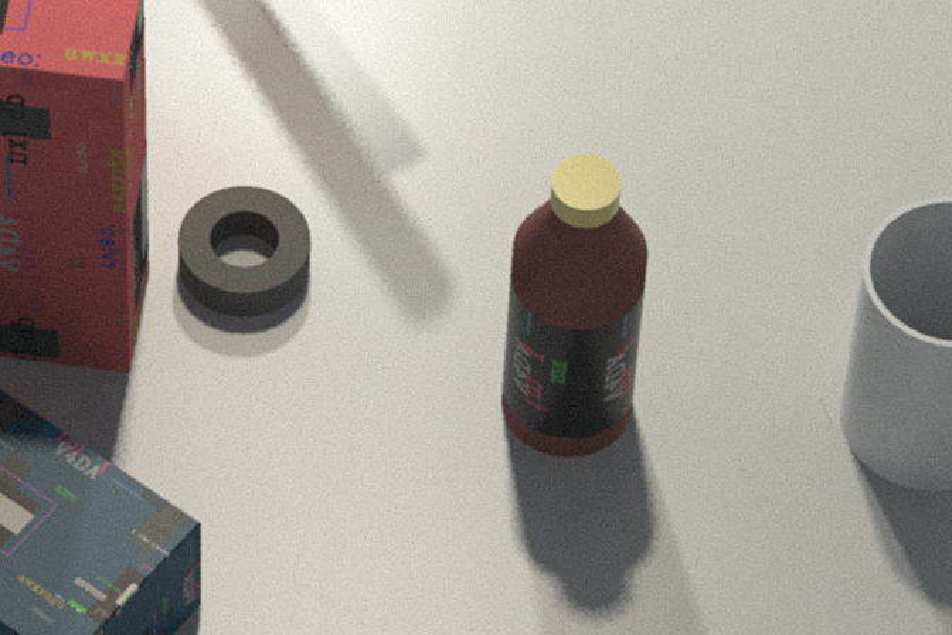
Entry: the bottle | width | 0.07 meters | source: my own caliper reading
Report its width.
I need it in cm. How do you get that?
Real size = 7.0 cm, as given
Answer: 7.0 cm
